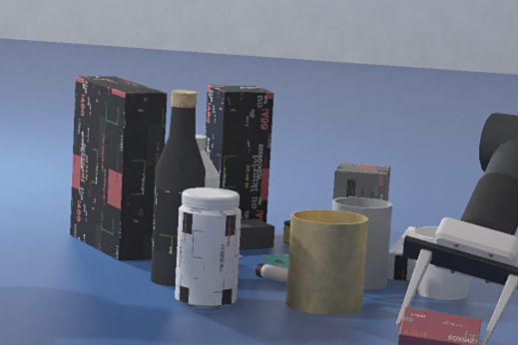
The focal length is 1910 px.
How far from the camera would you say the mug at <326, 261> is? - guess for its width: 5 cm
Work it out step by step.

True size ≈ 8.9 cm
Edges: (288, 259), (365, 264)
Size in pixels = √((365 − 288)² + (264 − 259)²) = 77 px
Distance = focal length × true size ÷ size in pixels = 1910 × 8.9 ÷ 77 = 220.8 cm
